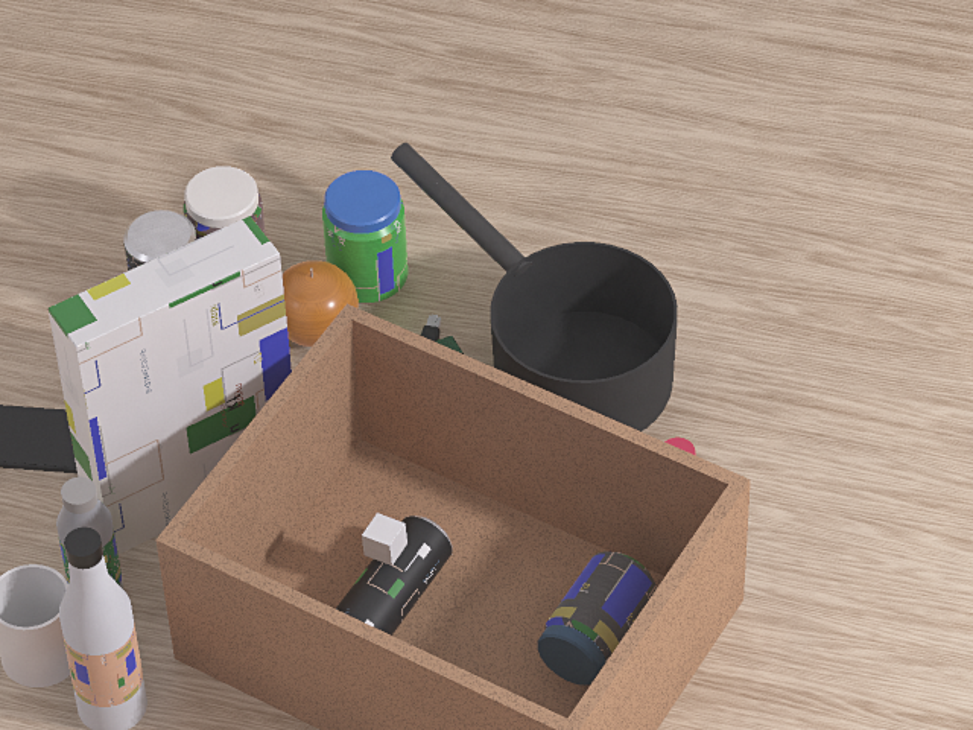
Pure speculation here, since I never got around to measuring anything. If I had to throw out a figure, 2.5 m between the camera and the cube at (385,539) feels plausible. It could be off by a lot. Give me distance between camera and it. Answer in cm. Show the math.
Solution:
Physical span ≈ 3.6 cm
Edge pixels: (365, 532), (403, 546)
Span in the image = √((403 - 365)² + (546 - 532)²) = 40 px
Focal length ≈ 3470 px
Depth = focal length · physical span / span in the image = 3470 · 3.6 / 40 = 312.3 cm
